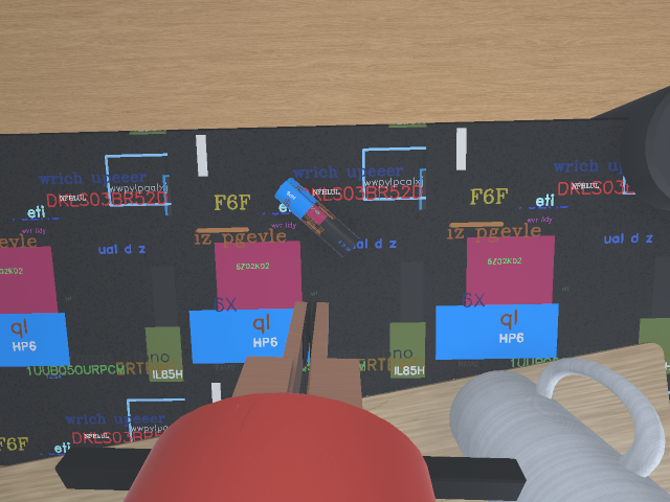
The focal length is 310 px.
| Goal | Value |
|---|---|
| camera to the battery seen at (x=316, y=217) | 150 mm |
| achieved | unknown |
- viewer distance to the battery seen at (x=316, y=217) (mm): 210
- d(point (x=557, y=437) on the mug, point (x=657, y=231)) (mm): 177
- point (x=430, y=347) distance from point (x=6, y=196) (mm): 340
